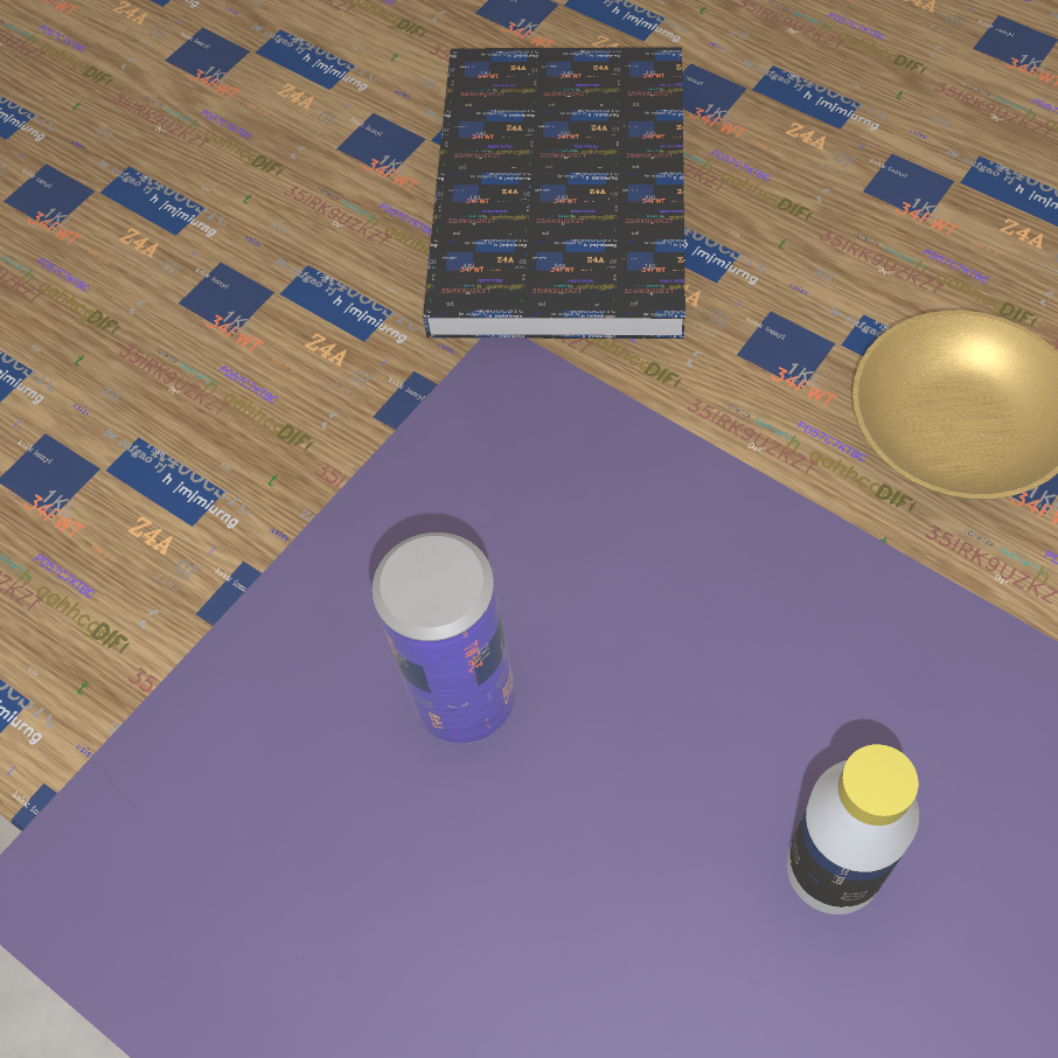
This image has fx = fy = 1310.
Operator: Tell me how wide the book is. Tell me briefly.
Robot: Maybe 155 mm.
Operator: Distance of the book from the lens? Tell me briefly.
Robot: I'd say 819 mm.
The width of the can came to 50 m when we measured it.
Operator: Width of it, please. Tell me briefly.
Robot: 50 m can't be right. It looks like about 50 mm.
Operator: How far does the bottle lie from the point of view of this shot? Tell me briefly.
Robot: About 538 mm from the camera.
